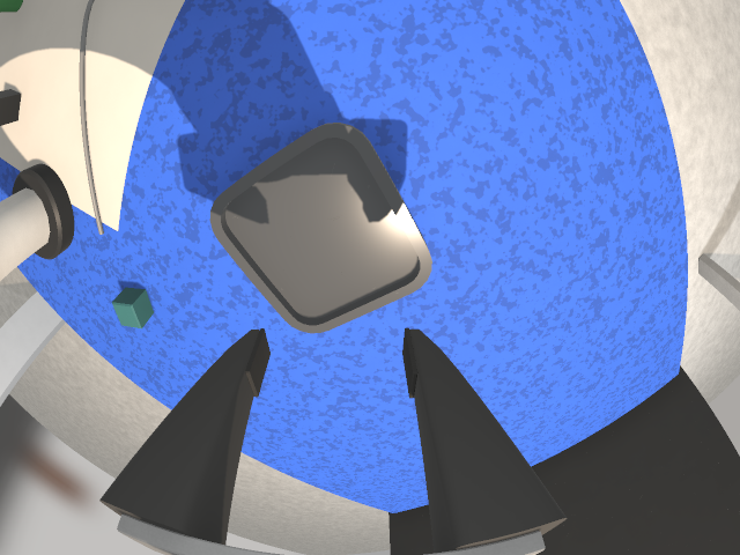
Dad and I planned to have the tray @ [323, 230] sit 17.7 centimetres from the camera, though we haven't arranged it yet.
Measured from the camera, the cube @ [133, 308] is 20.8 centimetres away.
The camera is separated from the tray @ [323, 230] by 20.1 centimetres.
